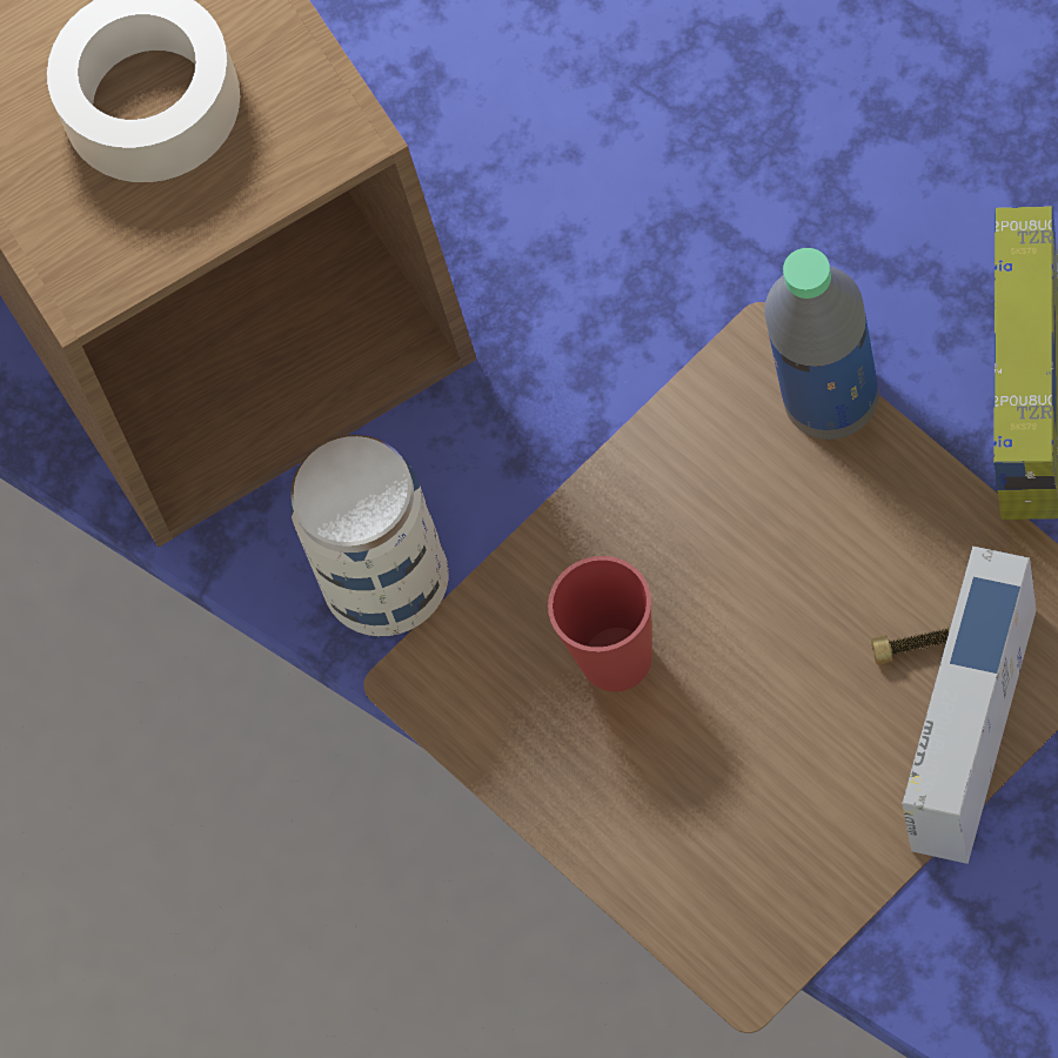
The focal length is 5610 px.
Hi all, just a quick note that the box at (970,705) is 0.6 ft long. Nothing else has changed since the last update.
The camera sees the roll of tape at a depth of 10.4 ft.
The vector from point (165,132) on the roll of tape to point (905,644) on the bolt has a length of 1.8 ft.
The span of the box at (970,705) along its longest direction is 0.6 ft.
